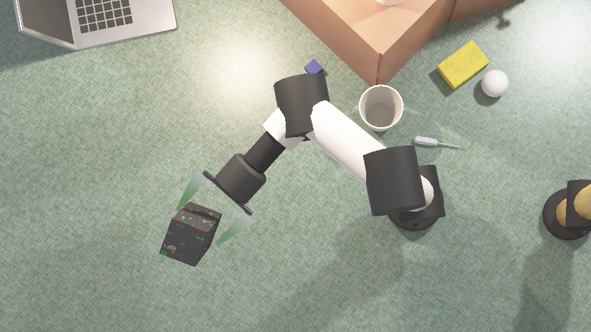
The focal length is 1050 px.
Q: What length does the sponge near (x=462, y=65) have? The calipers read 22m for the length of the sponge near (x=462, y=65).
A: About 0.1m, going by the photo. Is 22m a typo?
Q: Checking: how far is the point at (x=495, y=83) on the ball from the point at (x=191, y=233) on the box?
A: 0.7m.
